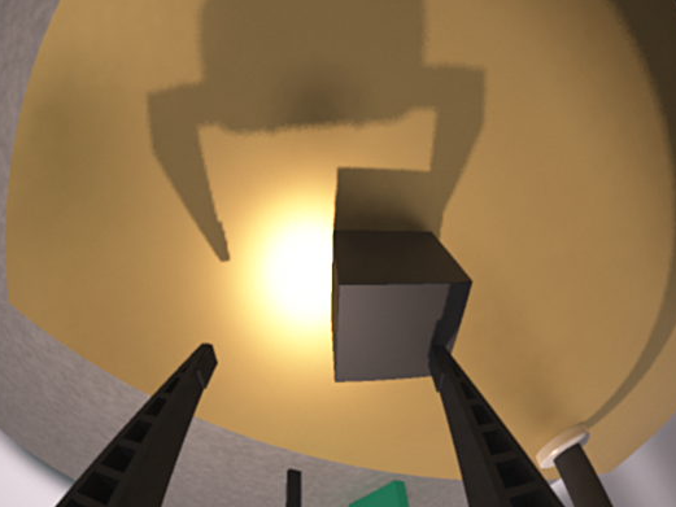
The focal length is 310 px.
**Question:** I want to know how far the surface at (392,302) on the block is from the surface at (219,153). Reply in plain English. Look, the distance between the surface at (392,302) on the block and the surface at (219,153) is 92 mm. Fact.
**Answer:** Between the surface at (392,302) on the block and the surface at (219,153), the distance is 92 mm.

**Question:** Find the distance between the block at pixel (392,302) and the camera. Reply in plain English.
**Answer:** Seen from the camera, the block at pixel (392,302) lies at a depth of 103 mm.

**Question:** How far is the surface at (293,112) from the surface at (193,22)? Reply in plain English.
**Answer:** The Euclidean distance from the surface at (293,112) to the surface at (193,22) measures 61 mm.

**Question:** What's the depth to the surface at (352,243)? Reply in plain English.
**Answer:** The surface at (352,243) sits 128 mm from the camera.

